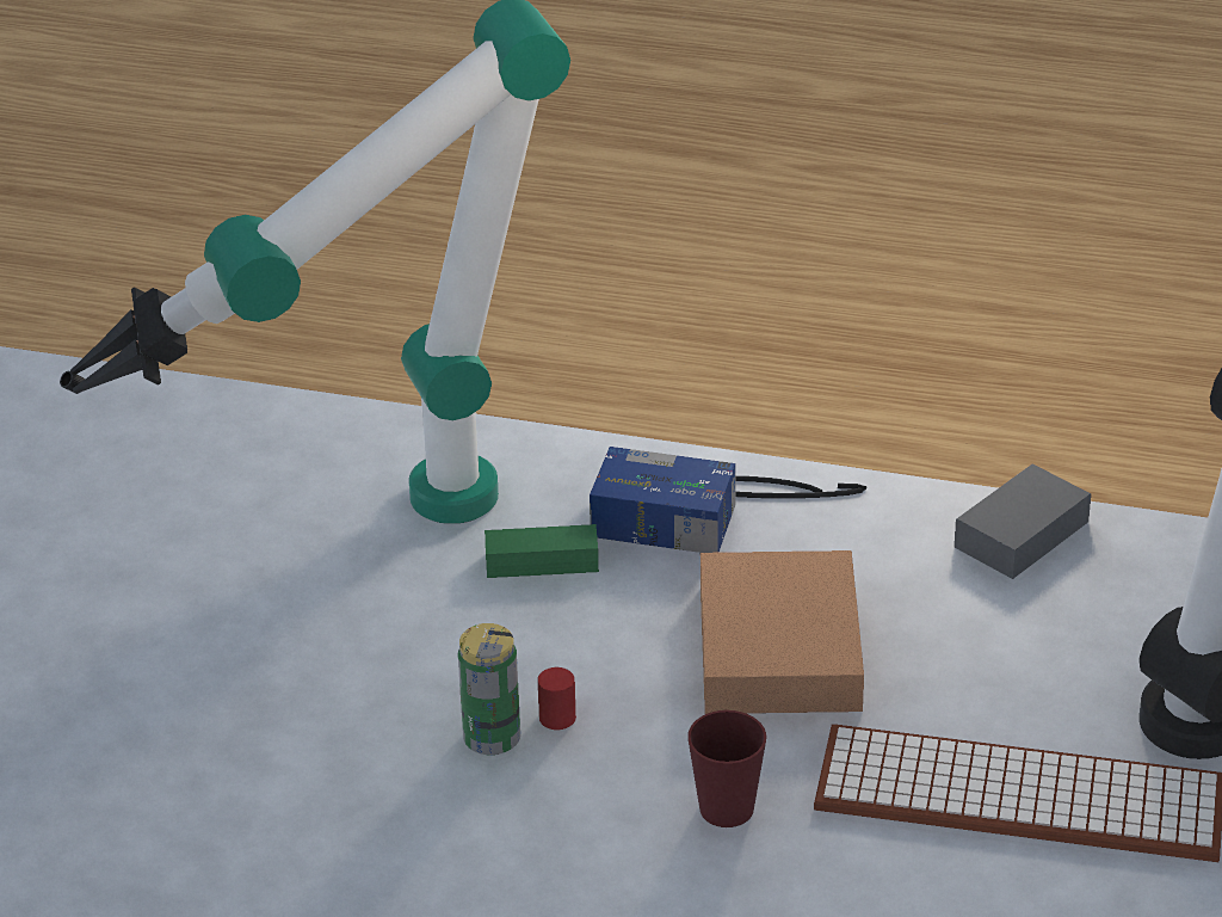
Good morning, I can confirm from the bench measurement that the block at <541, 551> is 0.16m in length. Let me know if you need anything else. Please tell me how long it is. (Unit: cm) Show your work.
Actual size ≈ 16.0 cm (given)
So the length is 16.0 cm.
